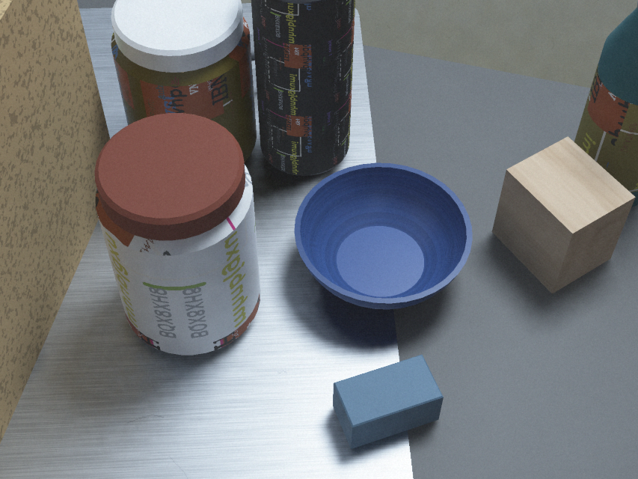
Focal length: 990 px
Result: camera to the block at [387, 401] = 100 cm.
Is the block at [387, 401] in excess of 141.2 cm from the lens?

no

